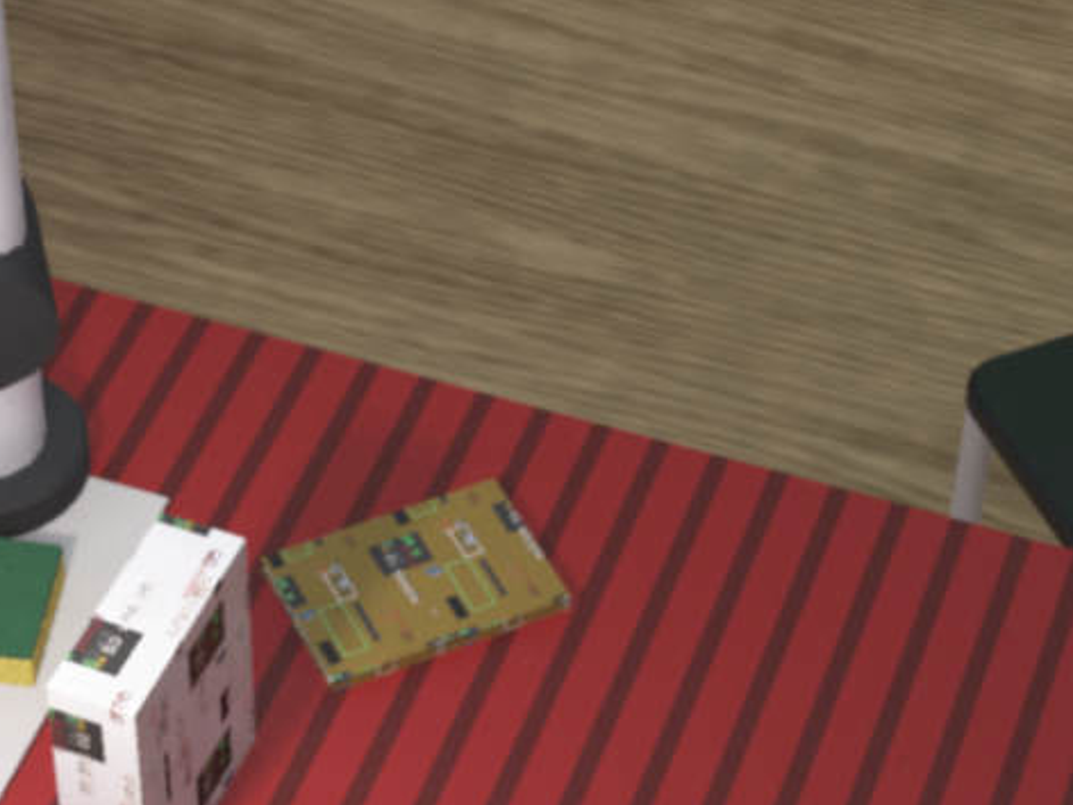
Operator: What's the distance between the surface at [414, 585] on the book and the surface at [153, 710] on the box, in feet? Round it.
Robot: 1 ft
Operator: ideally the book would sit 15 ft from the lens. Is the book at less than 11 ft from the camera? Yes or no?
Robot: Yes
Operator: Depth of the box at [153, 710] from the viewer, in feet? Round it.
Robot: 7 ft
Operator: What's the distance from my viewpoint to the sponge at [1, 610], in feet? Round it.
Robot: 8 ft
